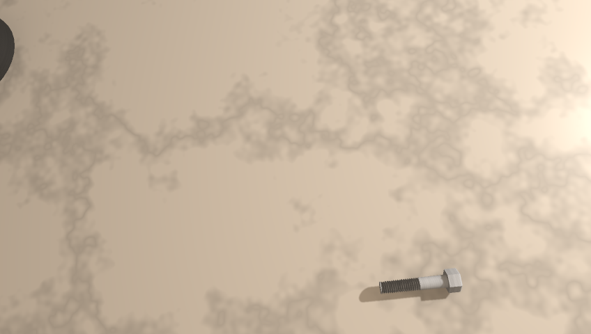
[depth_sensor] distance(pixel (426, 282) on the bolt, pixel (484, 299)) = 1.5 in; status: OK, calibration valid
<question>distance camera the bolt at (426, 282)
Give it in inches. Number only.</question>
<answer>9.5</answer>
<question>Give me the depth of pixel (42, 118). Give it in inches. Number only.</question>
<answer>12.5</answer>
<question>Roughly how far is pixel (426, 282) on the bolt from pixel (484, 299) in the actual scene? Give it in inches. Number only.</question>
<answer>1.5</answer>
